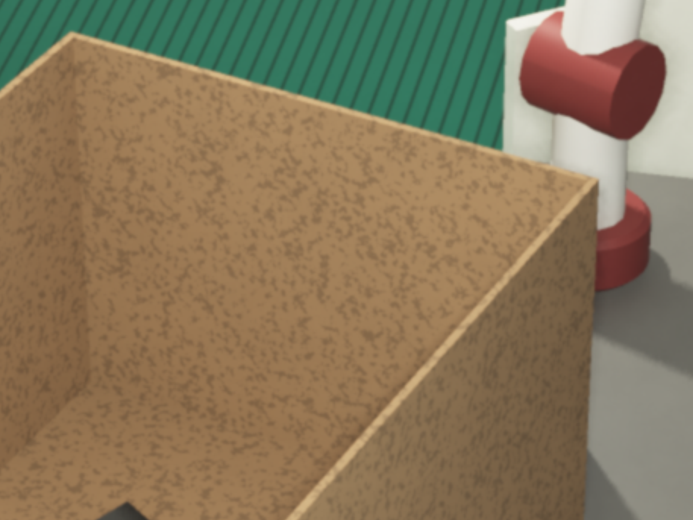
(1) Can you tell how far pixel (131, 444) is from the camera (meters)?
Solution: 1.9 m.
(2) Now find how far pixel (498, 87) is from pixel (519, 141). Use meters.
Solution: 1.3 m.
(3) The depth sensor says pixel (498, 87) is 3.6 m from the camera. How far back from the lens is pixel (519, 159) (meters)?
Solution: 1.7 m.
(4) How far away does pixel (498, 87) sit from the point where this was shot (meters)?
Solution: 3.6 m.
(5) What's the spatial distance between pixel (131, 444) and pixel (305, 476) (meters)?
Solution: 0.1 m.
